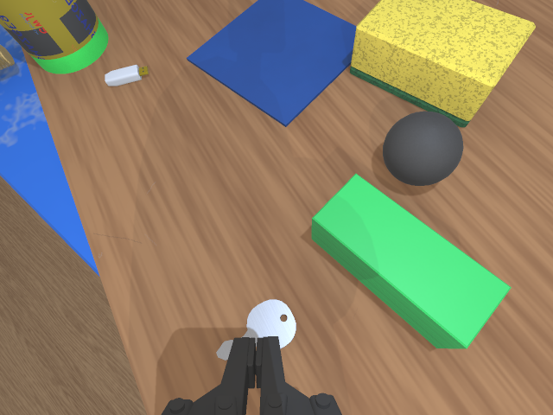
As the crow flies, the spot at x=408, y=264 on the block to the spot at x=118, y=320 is 161 mm.
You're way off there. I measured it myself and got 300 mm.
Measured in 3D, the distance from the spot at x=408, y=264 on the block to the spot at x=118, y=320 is 300 mm.
